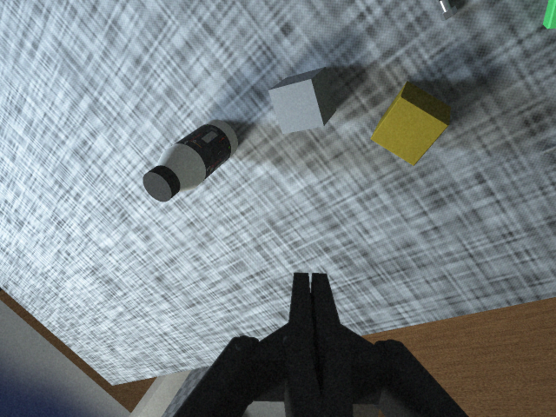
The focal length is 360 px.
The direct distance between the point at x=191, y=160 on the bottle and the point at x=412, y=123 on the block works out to 18.7 cm.
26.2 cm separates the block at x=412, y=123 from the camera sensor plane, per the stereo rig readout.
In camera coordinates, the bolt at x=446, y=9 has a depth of 24.4 cm.
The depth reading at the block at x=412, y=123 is 26.2 cm.
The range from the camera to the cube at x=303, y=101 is 28.7 cm.
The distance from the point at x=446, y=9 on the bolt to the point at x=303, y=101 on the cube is 11.6 cm.
